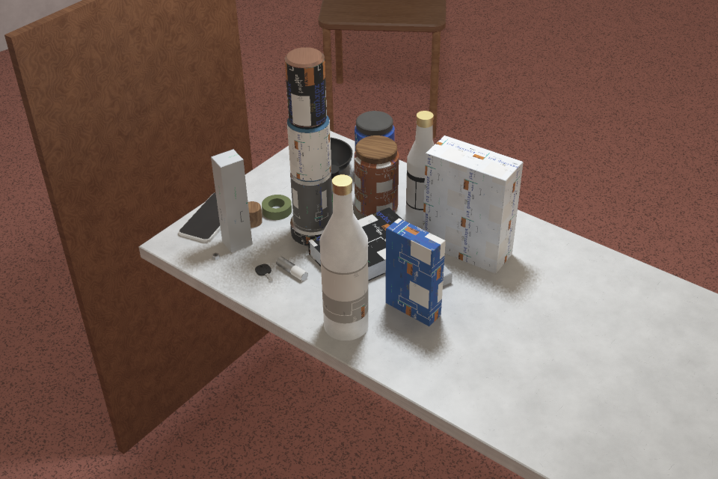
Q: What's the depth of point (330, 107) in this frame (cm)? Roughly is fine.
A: about 343cm
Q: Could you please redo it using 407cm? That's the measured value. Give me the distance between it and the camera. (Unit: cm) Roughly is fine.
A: 407cm
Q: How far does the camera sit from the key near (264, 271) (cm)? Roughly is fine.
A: about 202cm
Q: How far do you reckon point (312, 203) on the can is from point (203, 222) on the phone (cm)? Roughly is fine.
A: about 29cm
